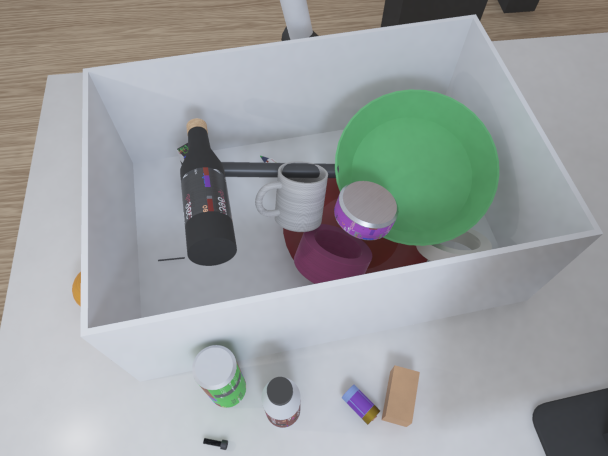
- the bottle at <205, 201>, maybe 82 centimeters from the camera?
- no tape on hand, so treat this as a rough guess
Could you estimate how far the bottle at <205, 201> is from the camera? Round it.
61 centimeters
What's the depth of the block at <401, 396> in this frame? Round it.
66 centimeters
